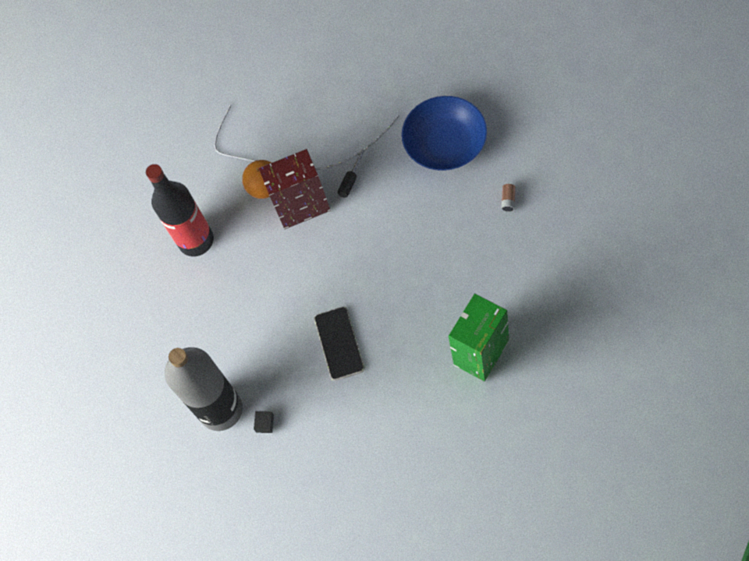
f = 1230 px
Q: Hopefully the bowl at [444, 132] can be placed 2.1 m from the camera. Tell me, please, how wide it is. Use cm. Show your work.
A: Distance from the camera: about 250.3 cm
Edge pixels: (402, 133), (486, 133)
Apparent size = 486 - 402 = 84 px
Actual size = distance from the camera * apparent size / focal length = 250.3 * 84 / 1230 = 17.1 cm
